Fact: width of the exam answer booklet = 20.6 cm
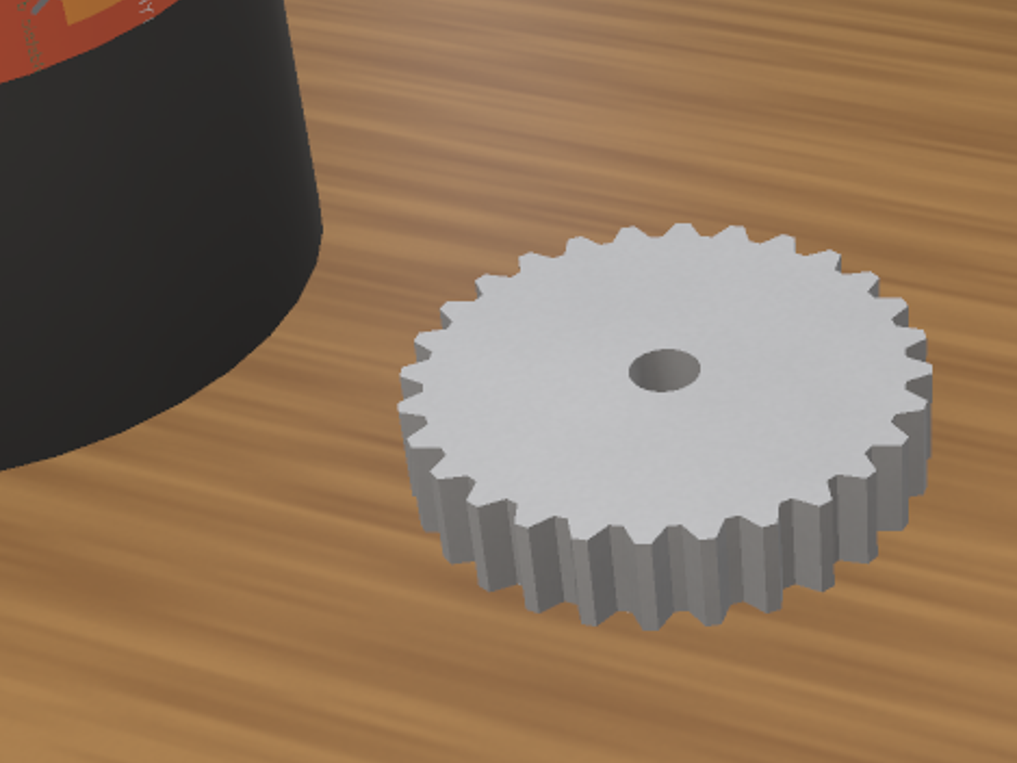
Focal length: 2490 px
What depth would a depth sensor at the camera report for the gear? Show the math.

Physical size: about 4.7 cm
Edges: (404, 440), (930, 413)
Size in pixels = sqrt((930 - 404)^2 + (440 - 413)^2) = 527 px
Distance = focal length * physical size / size in pixels = 2490 * 4.7 / 527 = 22.2 cm
